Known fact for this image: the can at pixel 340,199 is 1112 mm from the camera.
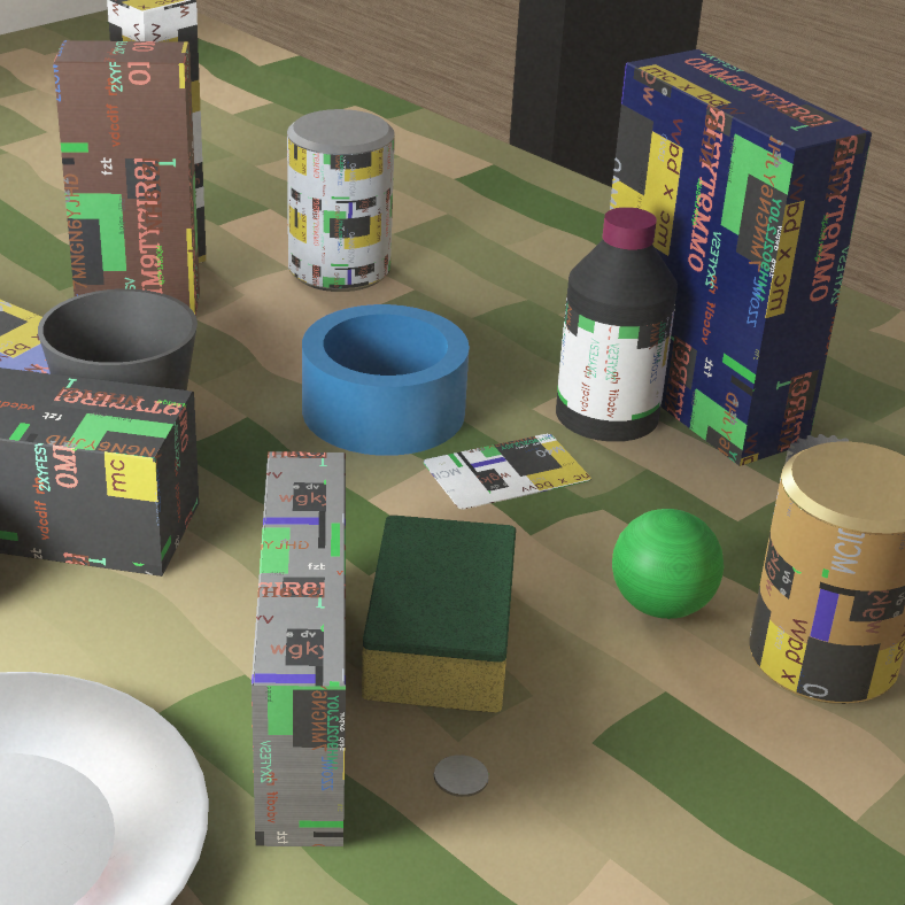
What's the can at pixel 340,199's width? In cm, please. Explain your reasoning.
Depth = 111.2 cm (your figure)
Edge pixels: (288, 200), (392, 200)
Size in pixels = 392 − 288 = 104 px
Focal length ≈ 1610 px
Real size = depth × size in pixels / focal length = 111.2 × 104 / 1610 = 7.2 cm
